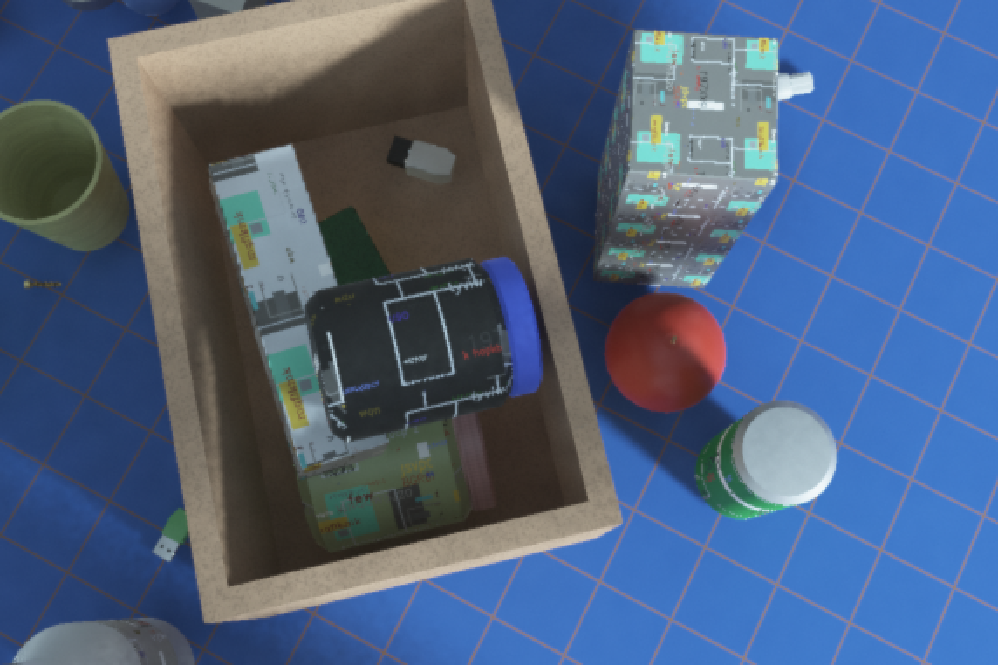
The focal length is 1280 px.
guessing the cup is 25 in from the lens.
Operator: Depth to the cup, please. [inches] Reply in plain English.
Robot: The camera is 31.5 in from the cup.
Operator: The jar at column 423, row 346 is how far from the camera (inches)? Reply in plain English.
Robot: I'd estimate 23.5 in.
